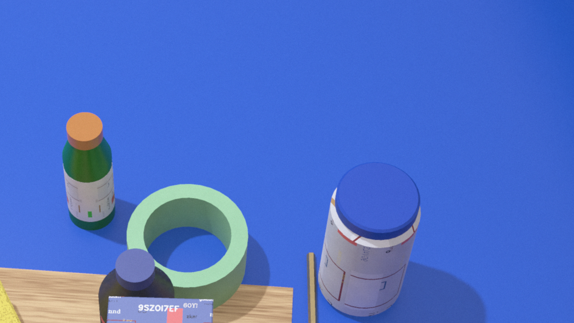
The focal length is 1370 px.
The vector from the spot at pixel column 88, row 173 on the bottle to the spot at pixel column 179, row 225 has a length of 11.6 centimetres.
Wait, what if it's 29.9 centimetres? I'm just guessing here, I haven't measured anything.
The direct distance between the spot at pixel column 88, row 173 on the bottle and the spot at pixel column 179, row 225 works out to 11.6 centimetres.
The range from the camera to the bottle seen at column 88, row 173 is 116 centimetres.
